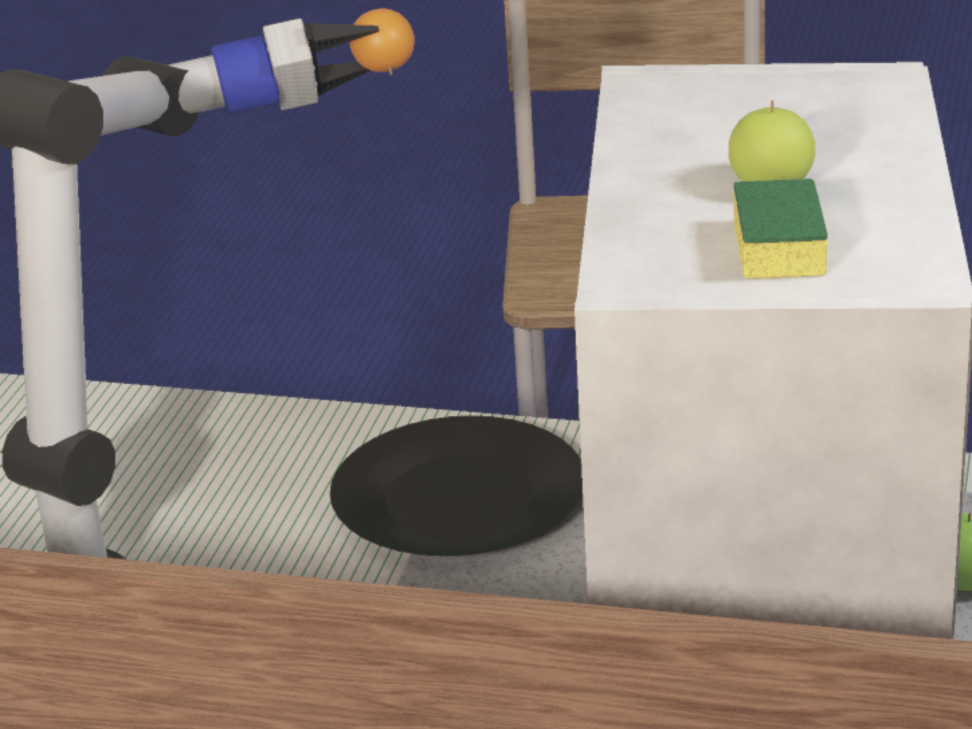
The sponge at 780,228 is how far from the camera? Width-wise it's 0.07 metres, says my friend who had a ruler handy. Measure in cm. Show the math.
Real size: about 7.0 cm (as stated)
Opposite edges: (736, 230), (824, 226)
Size in the image = sqrt((824 - 736)^2 + (230 - 226)^2) = 88 px
Focal length: about 2220 px
Distance from the camera = focal length * real size / size in the image = 2220 * 7.0 / 88 = 176.6 cm
